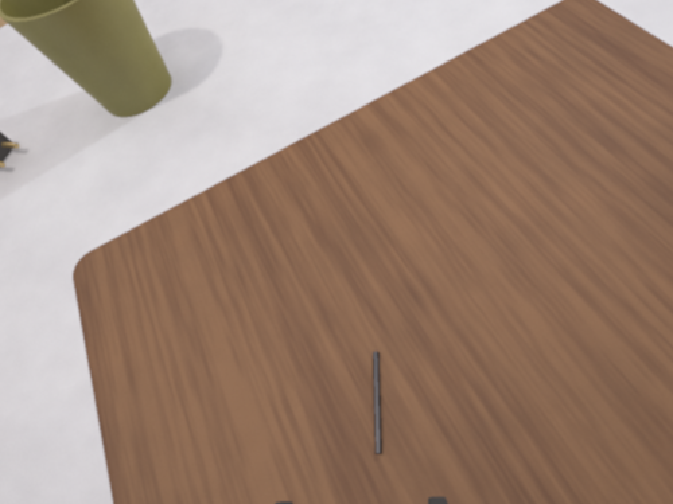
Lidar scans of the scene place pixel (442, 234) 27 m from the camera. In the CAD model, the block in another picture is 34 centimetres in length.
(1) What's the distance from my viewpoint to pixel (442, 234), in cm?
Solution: Roughly 26.7 centimetres. The 27 m figure must have the wrong number or unit.
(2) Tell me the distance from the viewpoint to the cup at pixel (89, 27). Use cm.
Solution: Around 33 centimetres
